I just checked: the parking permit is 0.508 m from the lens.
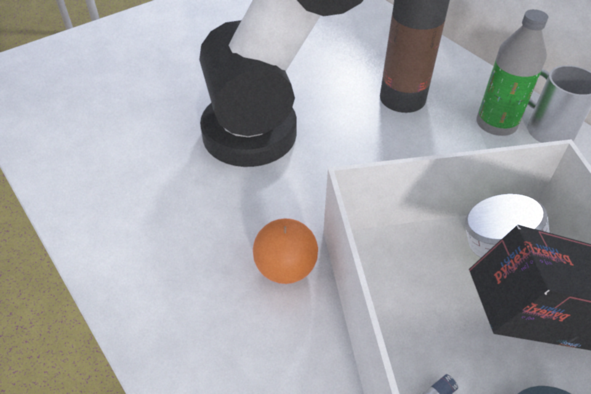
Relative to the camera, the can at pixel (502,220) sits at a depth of 0.597 m.
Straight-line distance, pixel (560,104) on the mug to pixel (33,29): 2.193 m.
